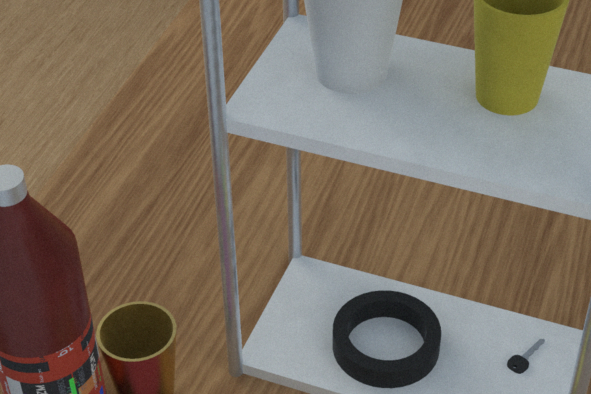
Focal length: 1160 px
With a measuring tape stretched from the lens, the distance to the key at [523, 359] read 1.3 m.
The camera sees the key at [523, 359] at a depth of 1.3 m.
